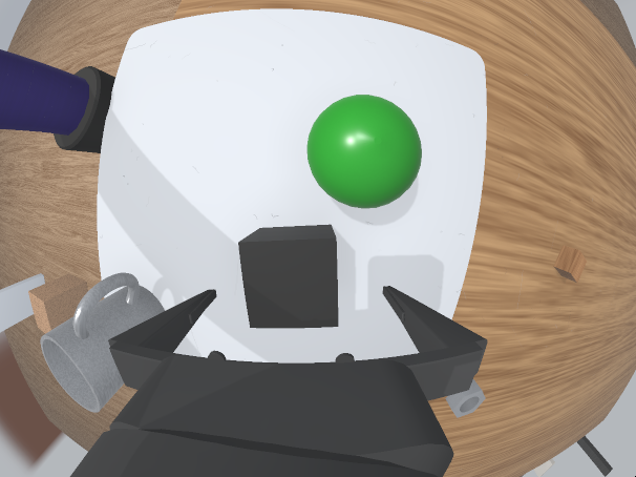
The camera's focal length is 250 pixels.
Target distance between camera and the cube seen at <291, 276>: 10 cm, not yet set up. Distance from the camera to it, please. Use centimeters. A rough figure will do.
about 13 cm
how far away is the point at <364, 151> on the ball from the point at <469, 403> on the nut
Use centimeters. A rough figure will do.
about 29 cm
